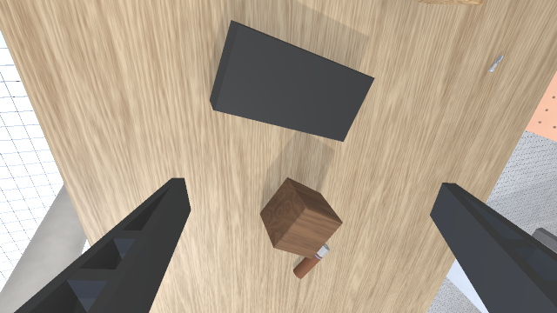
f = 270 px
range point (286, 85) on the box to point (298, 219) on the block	11 cm
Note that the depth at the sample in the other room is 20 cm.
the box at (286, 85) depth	19 cm
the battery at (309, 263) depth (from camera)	32 cm
